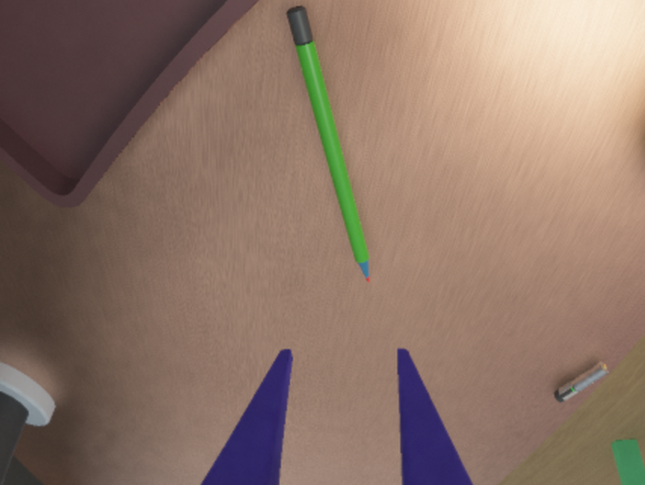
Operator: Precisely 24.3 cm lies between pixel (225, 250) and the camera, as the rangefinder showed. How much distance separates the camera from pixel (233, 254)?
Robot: Around 24.5 cm.
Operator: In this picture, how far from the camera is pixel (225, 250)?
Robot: 24.3 cm.
